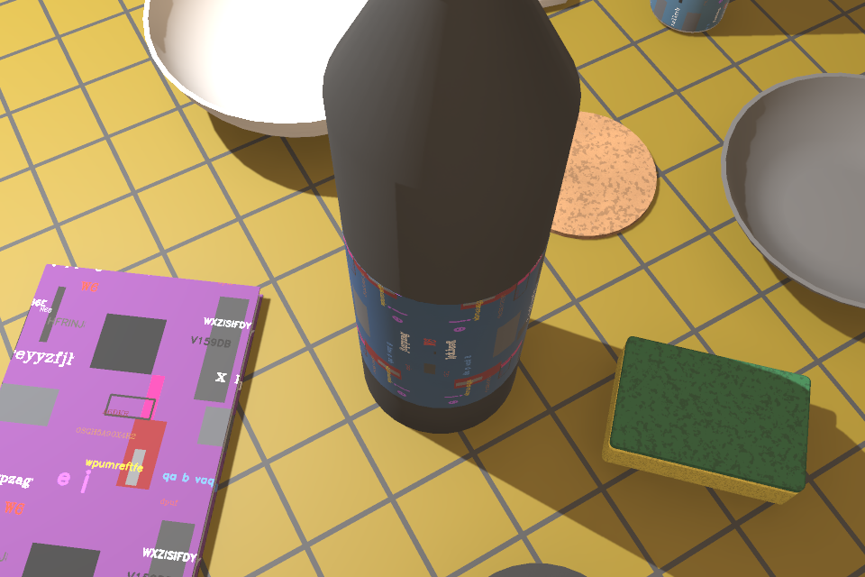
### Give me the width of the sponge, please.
About 69 mm

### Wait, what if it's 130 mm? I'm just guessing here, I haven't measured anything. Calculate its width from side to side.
About 69 mm

